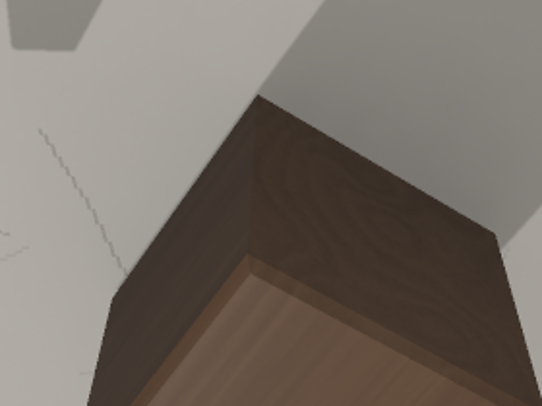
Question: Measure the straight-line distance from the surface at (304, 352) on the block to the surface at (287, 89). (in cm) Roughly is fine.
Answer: 4 cm

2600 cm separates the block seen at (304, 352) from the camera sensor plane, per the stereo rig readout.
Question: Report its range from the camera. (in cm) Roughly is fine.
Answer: That 2600 cm doesn't fit this picture. I'd estimate 12 cm.

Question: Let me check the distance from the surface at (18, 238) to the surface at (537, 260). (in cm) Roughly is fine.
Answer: 7 cm

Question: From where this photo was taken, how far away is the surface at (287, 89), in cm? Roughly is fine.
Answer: 15 cm

